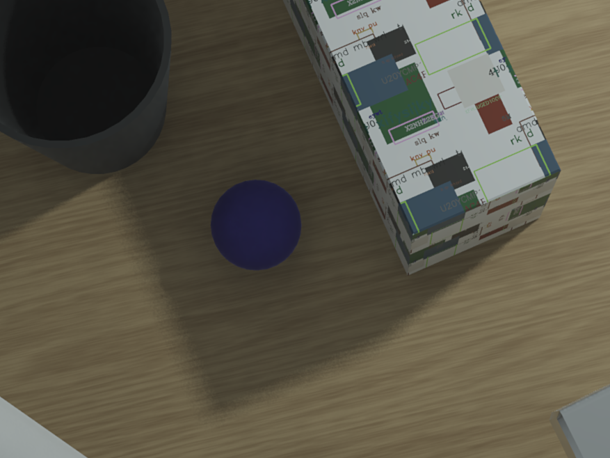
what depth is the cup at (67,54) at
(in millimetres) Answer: 880 millimeters.
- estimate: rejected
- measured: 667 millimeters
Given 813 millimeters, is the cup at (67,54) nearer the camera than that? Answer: Yes.
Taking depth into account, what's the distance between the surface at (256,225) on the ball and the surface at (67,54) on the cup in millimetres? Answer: 97 millimeters.
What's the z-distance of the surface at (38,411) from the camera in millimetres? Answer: 648 millimeters.
